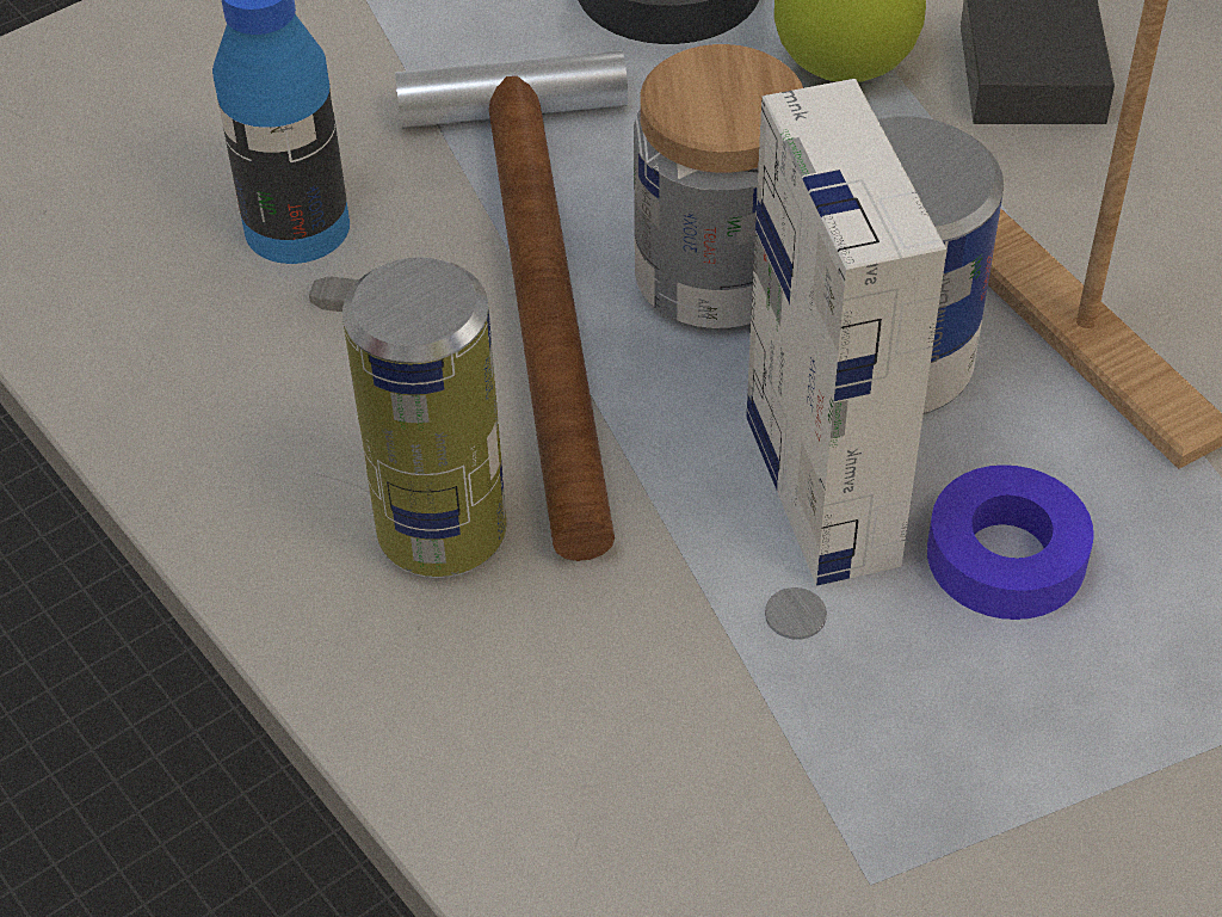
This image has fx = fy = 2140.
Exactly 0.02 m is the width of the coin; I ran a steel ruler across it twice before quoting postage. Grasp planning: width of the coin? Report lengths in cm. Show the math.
Actual size = 2.0 cm (your figure)
Answer: 2.0 cm
